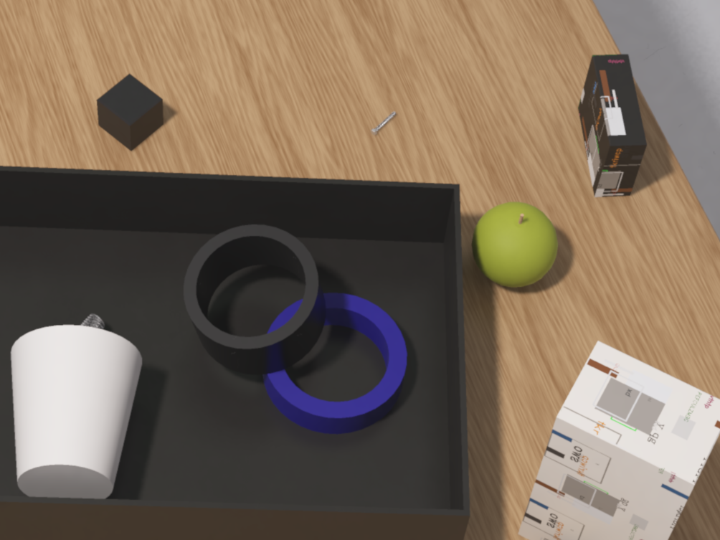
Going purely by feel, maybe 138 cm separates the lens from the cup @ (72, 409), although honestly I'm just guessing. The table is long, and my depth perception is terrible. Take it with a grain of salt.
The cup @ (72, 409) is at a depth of 126.8 cm.
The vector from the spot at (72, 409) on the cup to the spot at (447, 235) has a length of 31.8 cm.
